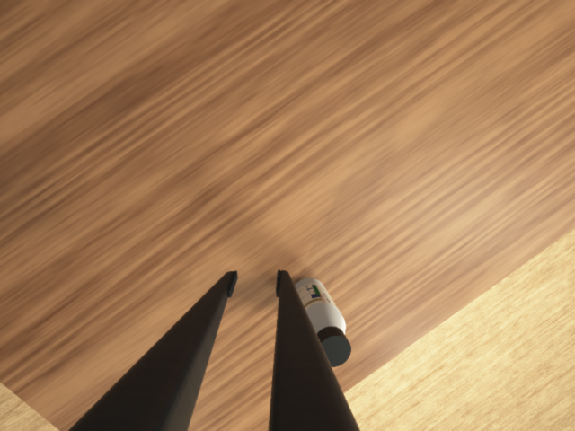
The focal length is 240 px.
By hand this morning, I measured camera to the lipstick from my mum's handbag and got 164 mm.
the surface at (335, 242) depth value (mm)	296
